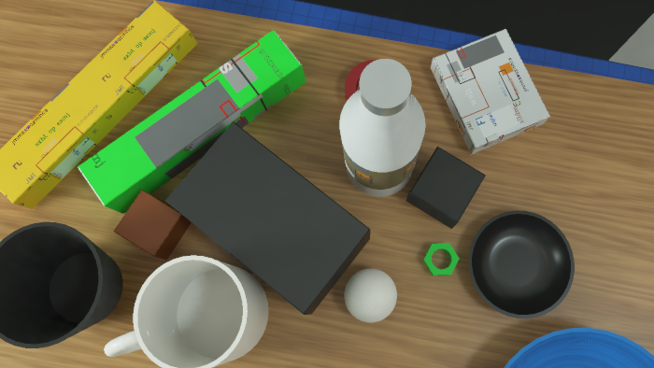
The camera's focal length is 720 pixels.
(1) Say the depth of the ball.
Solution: approx. 56.6 cm
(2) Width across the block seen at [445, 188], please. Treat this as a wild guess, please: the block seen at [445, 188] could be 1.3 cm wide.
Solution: approx. 4.6 cm
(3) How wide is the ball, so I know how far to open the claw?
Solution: approx. 4.1 cm
